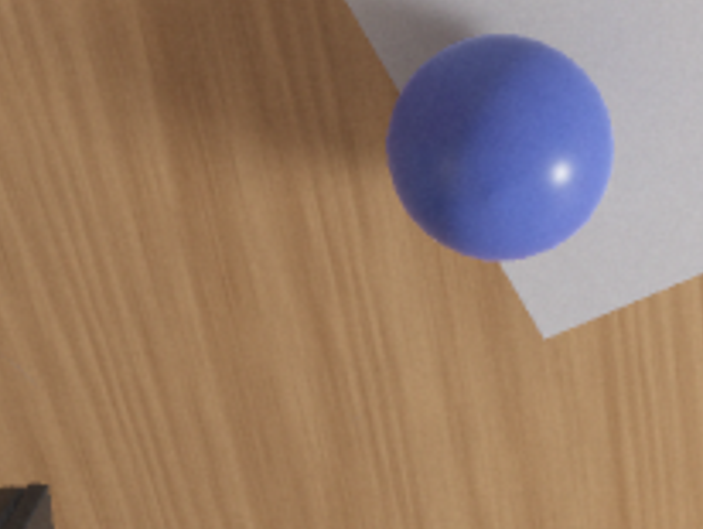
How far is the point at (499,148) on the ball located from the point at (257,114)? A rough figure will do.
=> roughly 0.06 m
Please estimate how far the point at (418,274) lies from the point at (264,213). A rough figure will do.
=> roughly 0.03 m
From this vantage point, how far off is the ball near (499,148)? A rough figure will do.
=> roughly 0.2 m
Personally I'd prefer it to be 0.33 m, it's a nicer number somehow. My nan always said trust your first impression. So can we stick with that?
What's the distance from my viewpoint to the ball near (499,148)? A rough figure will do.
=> roughly 0.2 m
